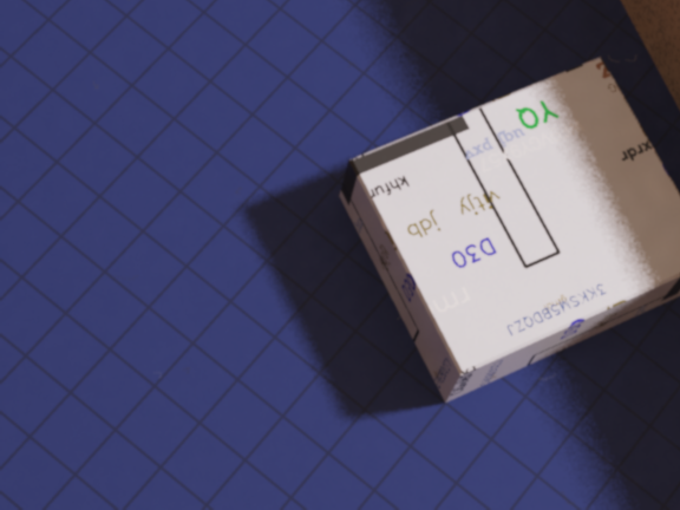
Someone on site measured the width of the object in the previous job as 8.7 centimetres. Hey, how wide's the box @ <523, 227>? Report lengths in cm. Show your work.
Depth ≈ 51.1 cm
Edge pixels: (386, 286), (660, 161)
Span in pixels = sqrt((660 - 386)^2 + (286 - 161)^2) = 301 px
Focal length ≈ 1830 px
True span = depth * span in pixels / focal length = 51.1 * 301 / 1830 = 8.4 cm
